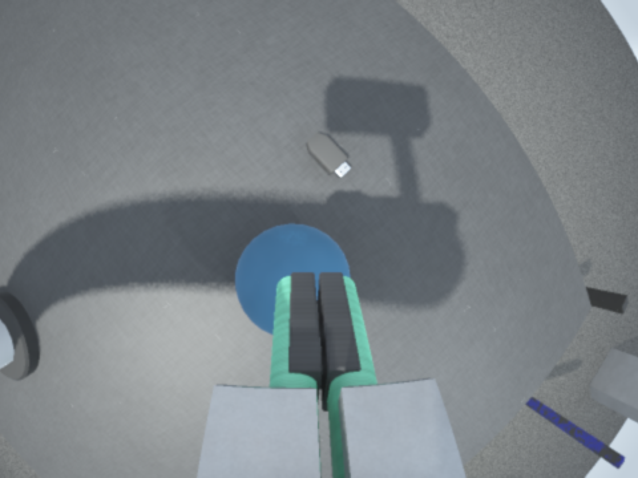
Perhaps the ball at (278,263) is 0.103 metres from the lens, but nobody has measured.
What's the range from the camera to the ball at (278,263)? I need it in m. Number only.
0.137
